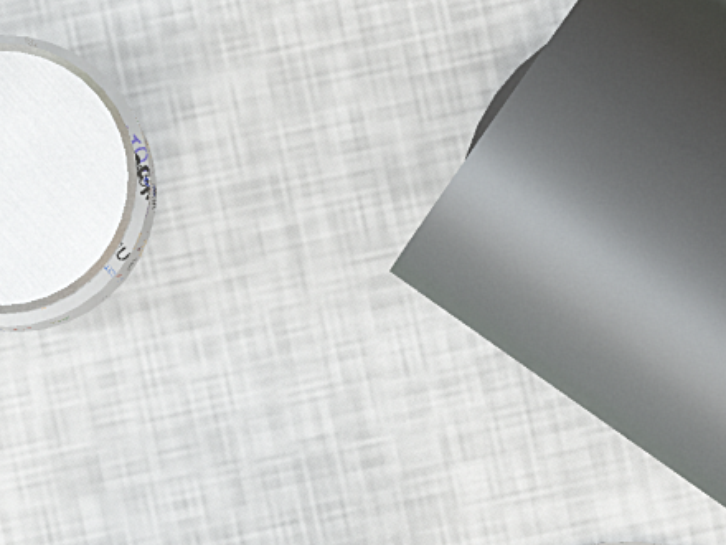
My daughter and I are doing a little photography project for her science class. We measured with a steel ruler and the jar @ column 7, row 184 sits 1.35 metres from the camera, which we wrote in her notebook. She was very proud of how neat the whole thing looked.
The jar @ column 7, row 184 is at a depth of 1.35 metres.
